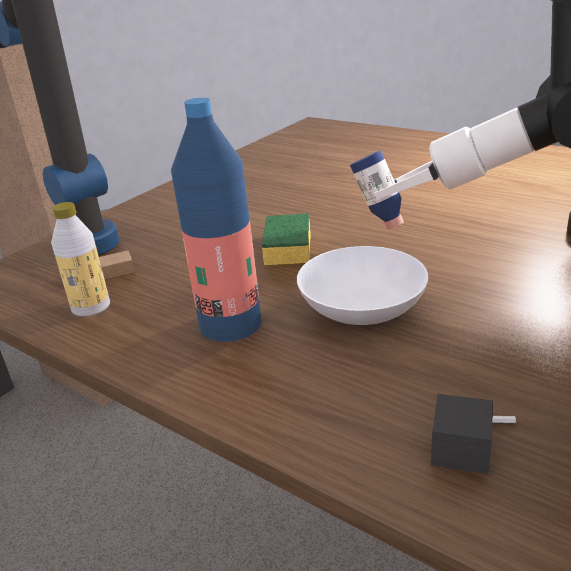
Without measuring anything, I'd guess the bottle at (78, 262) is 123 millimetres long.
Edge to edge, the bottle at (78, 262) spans 56 millimetres.
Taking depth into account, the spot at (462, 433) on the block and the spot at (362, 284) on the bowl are 369 millimetres apart.
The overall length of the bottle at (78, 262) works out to 169 millimetres.
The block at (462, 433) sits 603 millimetres from the camera.
